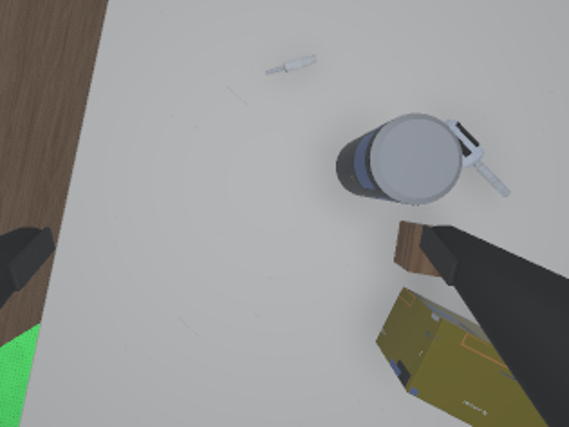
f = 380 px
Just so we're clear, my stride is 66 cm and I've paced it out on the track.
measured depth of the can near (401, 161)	22 cm.
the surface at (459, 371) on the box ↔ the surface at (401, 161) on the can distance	16 cm.
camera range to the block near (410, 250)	32 cm.
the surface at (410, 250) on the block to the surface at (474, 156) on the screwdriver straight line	10 cm.
